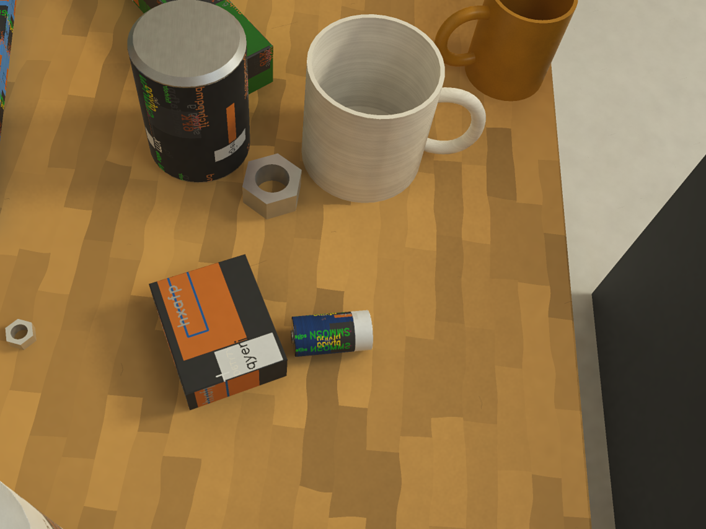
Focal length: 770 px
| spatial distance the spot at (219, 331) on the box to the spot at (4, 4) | 13 inches |
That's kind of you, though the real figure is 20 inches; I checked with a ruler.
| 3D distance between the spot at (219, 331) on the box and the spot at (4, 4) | 20 inches |
